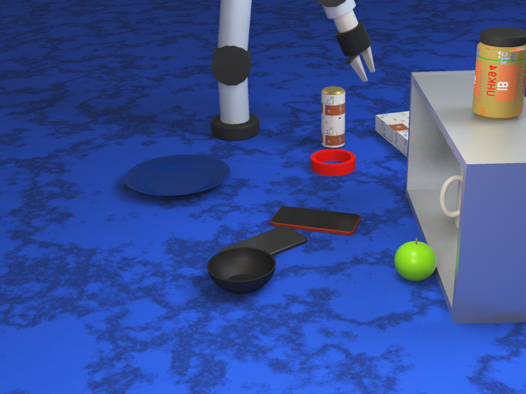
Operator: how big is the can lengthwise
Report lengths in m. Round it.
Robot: 0.14 meters.
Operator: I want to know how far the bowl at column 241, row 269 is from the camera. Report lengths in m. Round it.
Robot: 1.19 meters.
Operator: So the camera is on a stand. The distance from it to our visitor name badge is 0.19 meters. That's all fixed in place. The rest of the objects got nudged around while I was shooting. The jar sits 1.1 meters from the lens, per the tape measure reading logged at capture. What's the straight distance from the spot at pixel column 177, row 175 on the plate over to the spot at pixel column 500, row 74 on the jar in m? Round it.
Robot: 0.77 meters.
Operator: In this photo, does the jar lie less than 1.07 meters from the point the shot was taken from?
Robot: No.
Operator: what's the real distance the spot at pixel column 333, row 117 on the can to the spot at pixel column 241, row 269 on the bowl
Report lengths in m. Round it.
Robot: 0.6 meters.
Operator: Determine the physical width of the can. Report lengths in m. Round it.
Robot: 0.05 meters.
